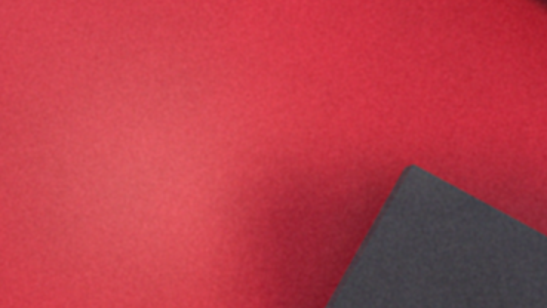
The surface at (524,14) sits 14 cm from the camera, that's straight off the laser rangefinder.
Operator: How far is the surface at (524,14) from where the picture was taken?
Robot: 14 cm
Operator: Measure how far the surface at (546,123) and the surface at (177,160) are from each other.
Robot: 8.1 cm
